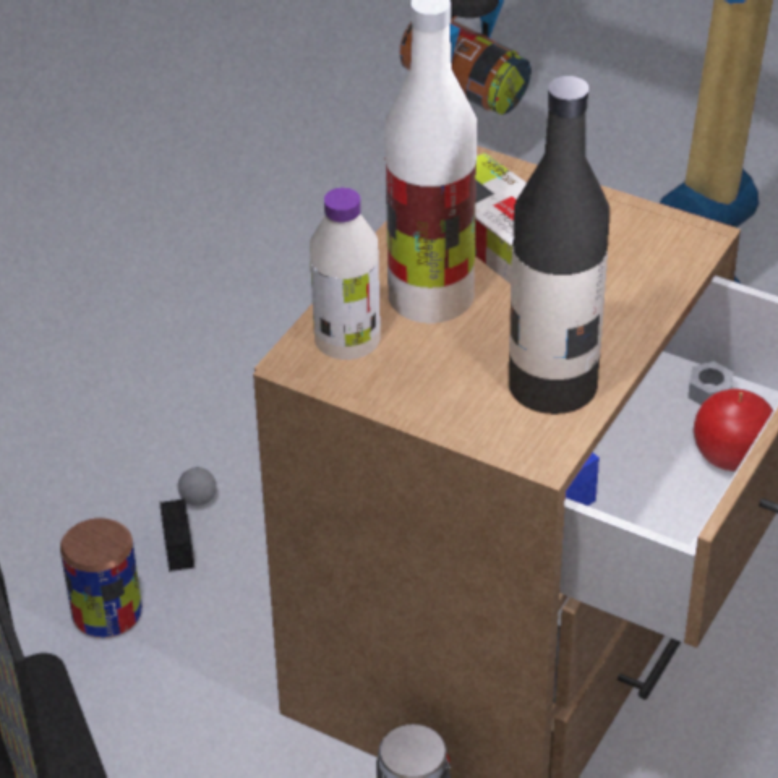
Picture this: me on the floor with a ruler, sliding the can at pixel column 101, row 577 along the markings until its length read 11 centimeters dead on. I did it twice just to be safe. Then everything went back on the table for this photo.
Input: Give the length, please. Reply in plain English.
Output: It's 11 centimeters long.
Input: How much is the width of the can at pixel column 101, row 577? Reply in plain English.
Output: 6 centimeters
